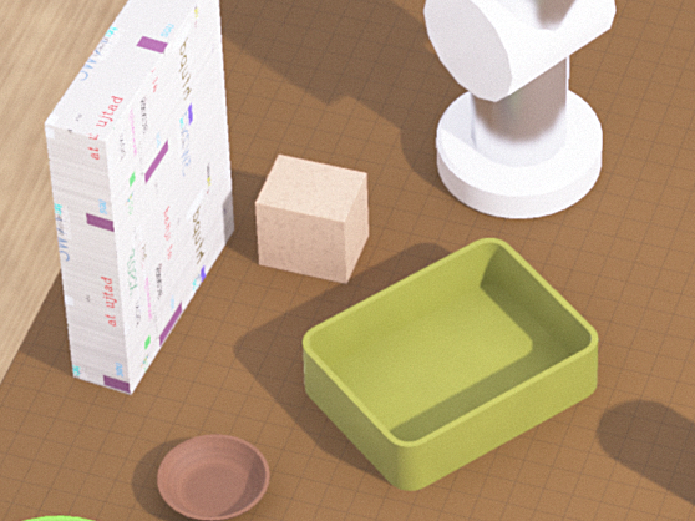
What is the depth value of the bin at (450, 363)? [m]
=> 3.48
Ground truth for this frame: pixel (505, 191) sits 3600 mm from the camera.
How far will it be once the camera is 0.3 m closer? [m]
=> 3.3
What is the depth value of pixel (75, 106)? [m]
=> 3.31
